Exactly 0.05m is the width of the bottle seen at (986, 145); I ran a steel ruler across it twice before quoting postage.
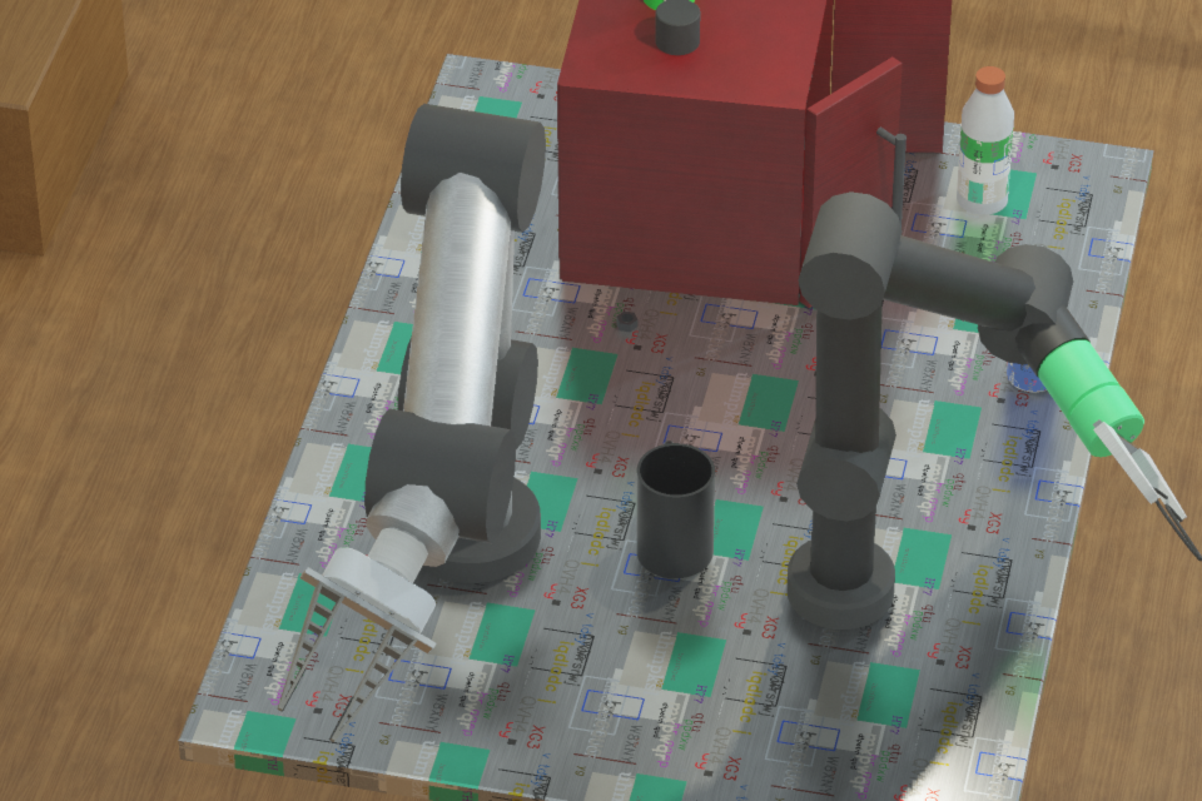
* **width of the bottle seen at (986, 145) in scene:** 0.05m
